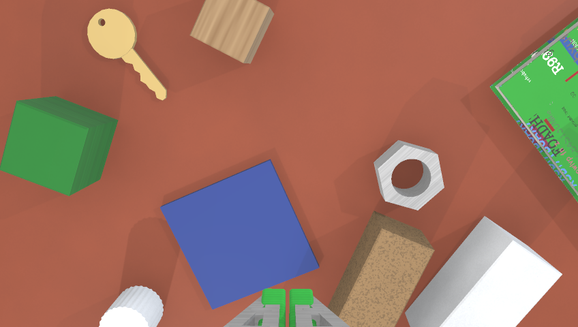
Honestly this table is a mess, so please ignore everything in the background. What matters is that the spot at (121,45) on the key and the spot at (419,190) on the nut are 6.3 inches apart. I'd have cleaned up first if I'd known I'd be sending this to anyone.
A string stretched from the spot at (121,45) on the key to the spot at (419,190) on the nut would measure 6.3 inches.
